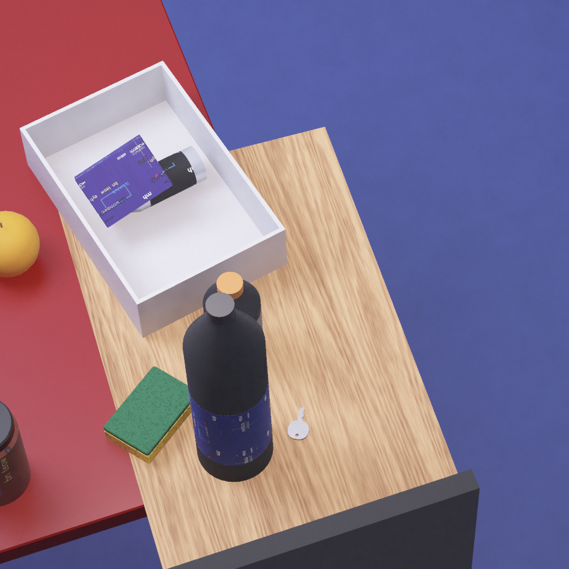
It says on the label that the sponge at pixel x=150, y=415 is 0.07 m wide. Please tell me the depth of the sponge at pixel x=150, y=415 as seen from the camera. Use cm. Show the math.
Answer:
True size ≈ 7.0 cm (as stated)
Edge pixels: (128, 396), (174, 433)
Size in pixels = √((174 − 128)² + (433 − 396)²) = 59 px
Focal length ≈ 2120 px
Depth = focal length × true size / size in pixels = 2120 × 7.0 / 59 = 251.5 cm
